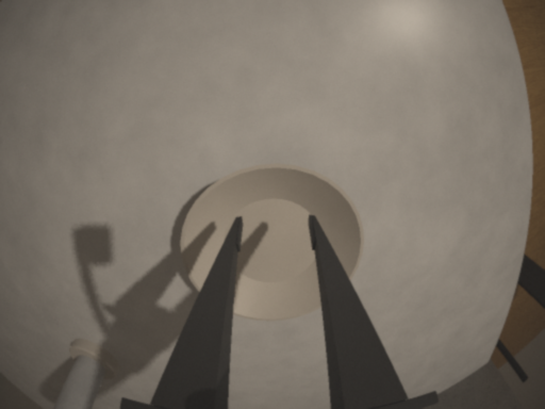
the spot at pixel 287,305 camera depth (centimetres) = 23.6
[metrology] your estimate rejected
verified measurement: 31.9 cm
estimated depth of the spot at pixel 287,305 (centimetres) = 31.9
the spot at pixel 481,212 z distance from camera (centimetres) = 31.6
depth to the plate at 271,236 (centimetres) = 29.9
